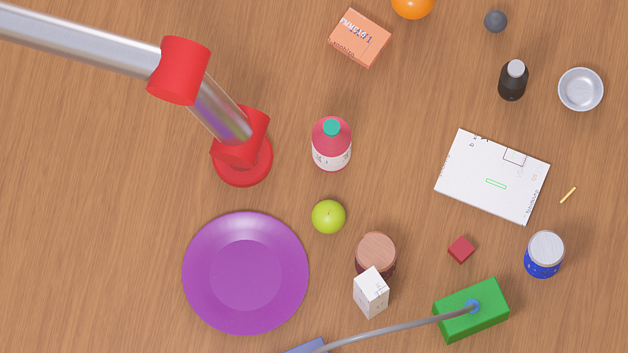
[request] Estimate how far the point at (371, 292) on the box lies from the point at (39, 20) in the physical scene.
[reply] I get 0.74 m.
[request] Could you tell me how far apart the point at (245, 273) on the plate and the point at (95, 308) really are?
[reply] About 0.27 m.
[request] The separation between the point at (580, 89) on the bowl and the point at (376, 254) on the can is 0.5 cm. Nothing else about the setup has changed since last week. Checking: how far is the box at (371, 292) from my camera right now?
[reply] Approximately 4.77 m.
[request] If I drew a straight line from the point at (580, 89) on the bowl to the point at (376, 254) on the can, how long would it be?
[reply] That 0.5 cm doesn't fit this picture. I'd estimate 0.5 m.
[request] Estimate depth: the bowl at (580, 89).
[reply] Estimated at 5.03 m.
